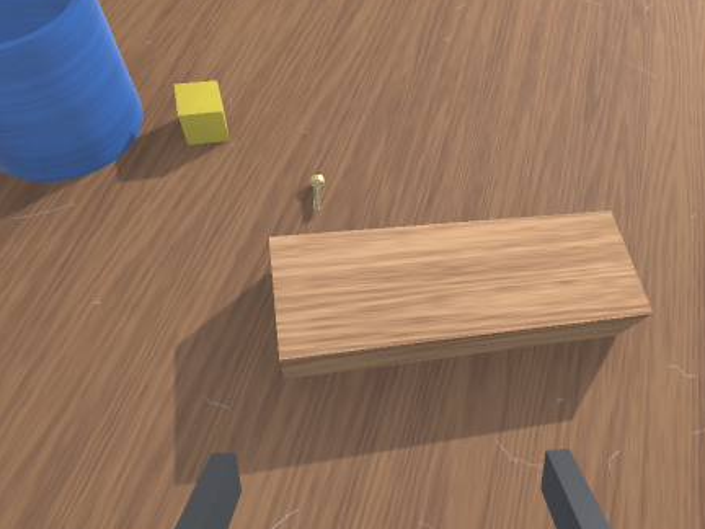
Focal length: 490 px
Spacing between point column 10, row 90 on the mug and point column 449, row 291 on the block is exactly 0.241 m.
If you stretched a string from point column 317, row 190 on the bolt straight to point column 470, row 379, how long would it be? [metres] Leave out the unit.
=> 0.153
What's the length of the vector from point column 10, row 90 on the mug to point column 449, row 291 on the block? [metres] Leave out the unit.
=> 0.241
